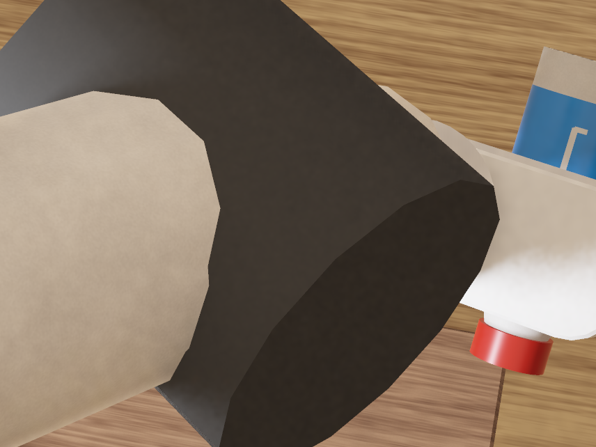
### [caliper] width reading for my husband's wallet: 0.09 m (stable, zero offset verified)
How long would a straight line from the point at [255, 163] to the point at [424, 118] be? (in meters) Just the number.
0.108

